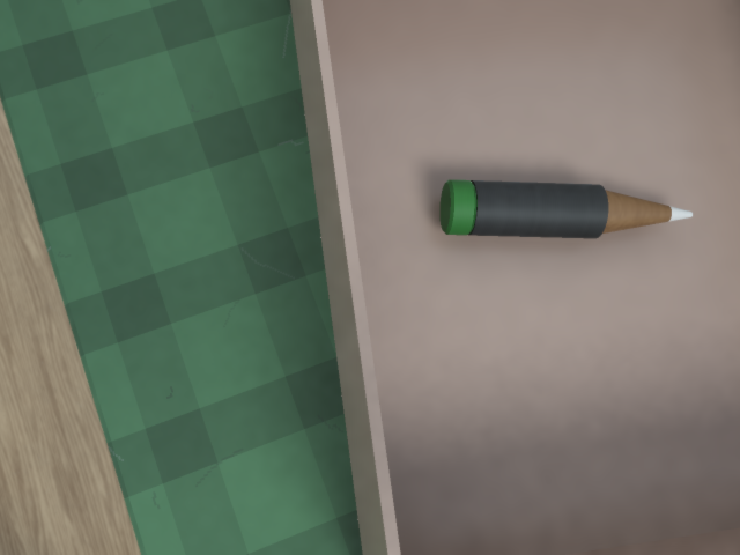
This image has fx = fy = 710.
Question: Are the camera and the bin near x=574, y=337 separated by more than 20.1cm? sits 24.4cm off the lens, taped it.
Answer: yes

